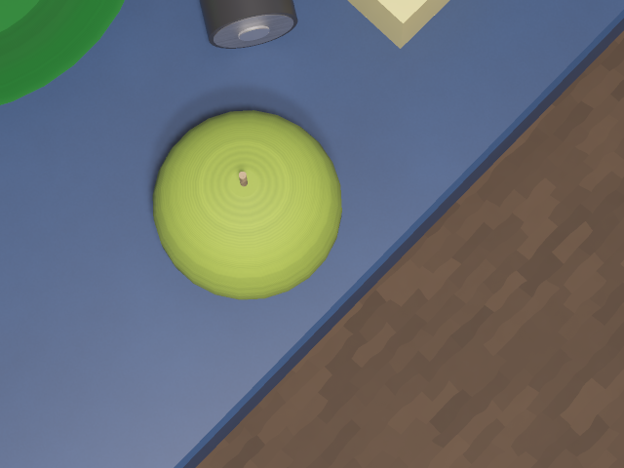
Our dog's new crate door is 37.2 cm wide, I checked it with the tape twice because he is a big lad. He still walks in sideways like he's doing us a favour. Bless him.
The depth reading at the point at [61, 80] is 70.4 cm.
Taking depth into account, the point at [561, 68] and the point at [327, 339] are 90.5 cm apart.
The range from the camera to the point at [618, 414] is 157.6 cm.
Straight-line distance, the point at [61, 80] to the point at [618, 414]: 96 cm.
